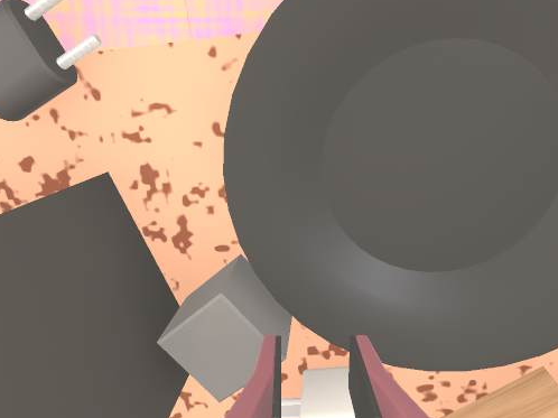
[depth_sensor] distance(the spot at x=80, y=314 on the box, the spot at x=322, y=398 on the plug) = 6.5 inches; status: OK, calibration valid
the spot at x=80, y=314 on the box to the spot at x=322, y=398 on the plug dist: 6.5 inches
